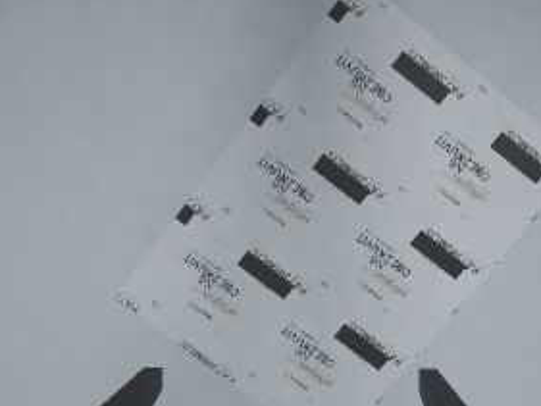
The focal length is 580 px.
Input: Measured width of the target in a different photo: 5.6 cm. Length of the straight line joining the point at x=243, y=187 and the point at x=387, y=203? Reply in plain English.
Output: Measured in 3D, the distance from the point at x=243, y=187 to the point at x=387, y=203 is 10.7 cm.
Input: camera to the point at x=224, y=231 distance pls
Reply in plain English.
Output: The camera sees the point at x=224, y=231 at a depth of 43.8 cm.
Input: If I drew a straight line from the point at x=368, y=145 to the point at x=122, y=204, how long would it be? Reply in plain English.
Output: Taking depth into account, the point at x=368, y=145 and the point at x=122, y=204 are 18.7 cm apart.
